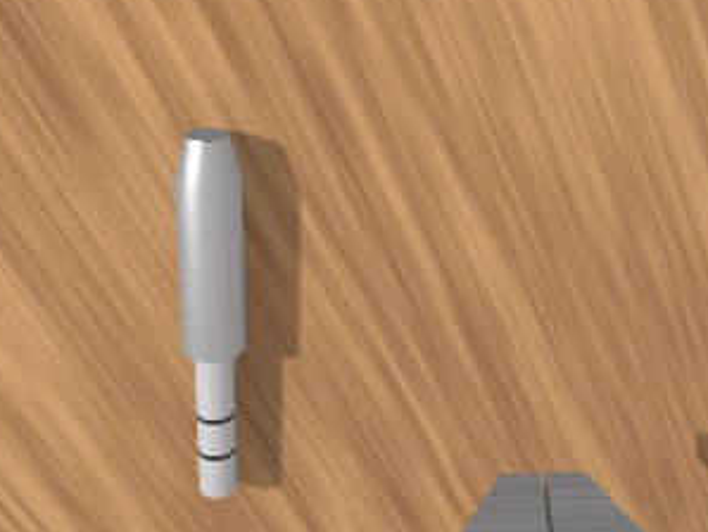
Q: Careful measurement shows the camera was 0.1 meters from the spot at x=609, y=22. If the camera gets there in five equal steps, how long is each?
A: 0.02 meters
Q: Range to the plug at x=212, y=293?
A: Approx. 0.109 meters
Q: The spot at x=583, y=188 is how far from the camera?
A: Approx. 0.109 meters
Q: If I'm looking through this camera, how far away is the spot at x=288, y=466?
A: Approx. 0.13 meters
